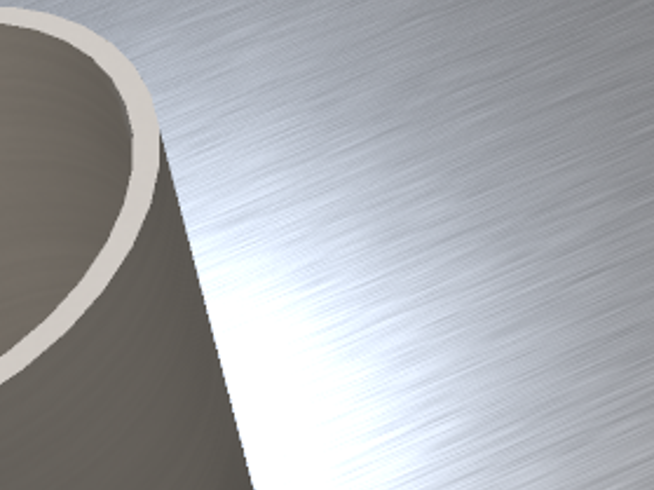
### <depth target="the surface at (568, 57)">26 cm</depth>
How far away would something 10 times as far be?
It works out to 260 cm.

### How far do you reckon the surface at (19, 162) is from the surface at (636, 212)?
I get 11.3 cm.

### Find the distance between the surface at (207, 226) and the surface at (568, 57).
It comes to 8.1 cm.

